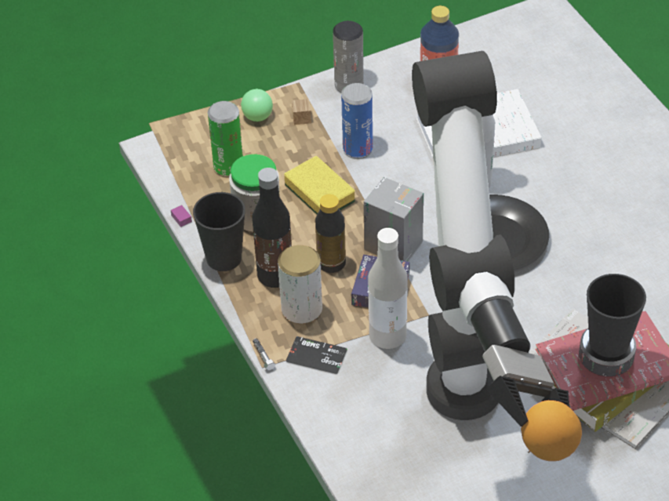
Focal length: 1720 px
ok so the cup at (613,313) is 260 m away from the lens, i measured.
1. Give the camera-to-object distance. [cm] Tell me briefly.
About 262 cm, going by the photo. Is 260 m a typo?
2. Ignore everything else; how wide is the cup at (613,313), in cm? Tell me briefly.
Just about 8 cm.
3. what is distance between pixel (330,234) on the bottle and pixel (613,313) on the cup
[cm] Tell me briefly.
47 cm
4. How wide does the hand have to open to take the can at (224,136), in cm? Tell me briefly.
Just about 5 cm.
